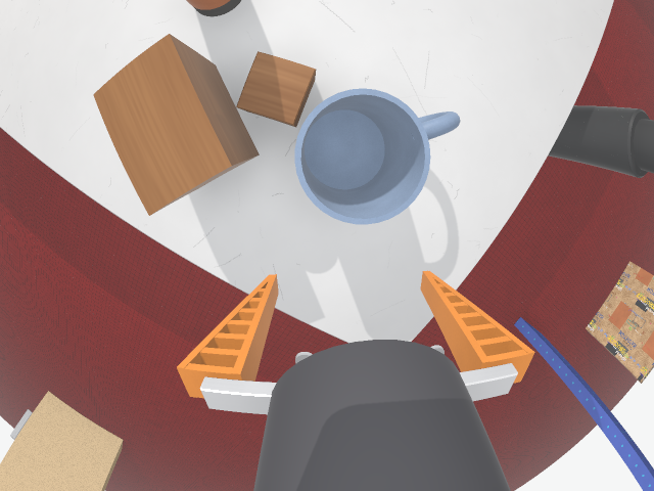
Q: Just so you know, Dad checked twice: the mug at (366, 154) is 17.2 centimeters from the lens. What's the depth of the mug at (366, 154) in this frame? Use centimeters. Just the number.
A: 17.2
